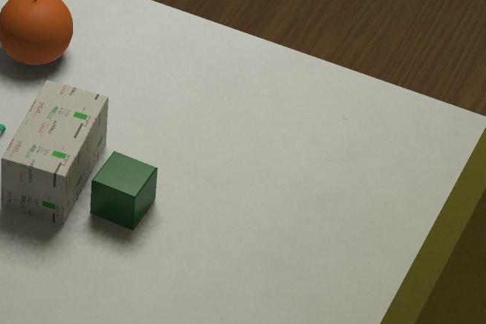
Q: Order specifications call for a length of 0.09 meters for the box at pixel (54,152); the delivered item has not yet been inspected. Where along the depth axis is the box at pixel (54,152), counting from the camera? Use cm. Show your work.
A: Real span ≈ 14.1 cm
Endpoints: (21, 213), (85, 91)
Span in pixels = √((85 - 21)² + (213 - 91)²) = 138 px
Focal length ≈ 2090 px
Distance from the camera = focal length × real span / span in pixels = 2090 × 14.1 / 138 = 213.5 cm
